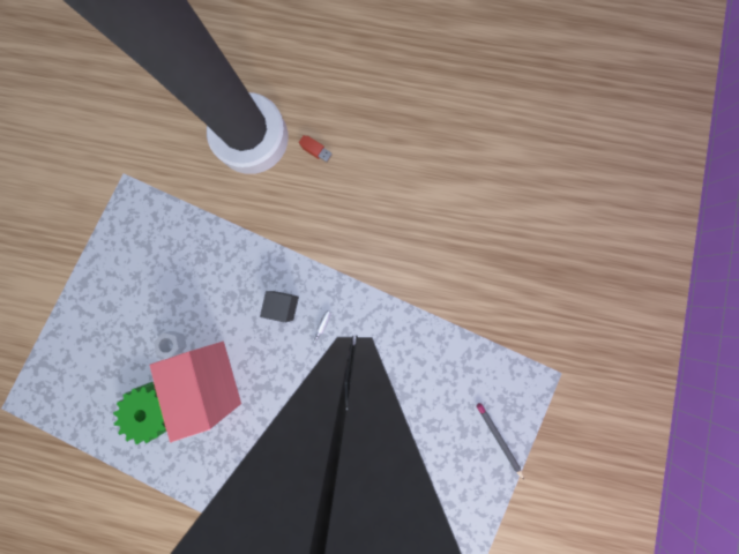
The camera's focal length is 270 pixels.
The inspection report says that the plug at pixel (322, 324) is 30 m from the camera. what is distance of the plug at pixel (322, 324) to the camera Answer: I think there's been a mix-up: it looks like 30 centimetres, not 30 m.
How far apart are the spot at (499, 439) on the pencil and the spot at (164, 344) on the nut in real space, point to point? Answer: 38.8 centimetres
